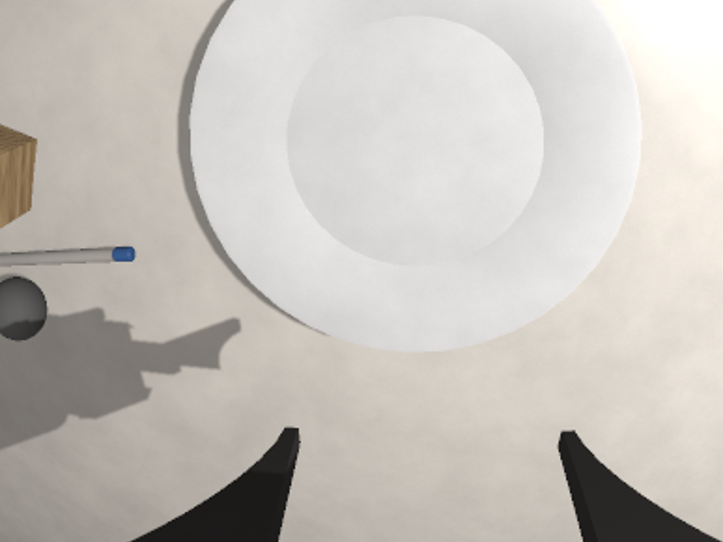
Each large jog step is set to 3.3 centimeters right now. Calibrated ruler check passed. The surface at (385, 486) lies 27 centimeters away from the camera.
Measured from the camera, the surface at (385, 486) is 27 centimeters away.
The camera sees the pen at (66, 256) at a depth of 22 centimeters.
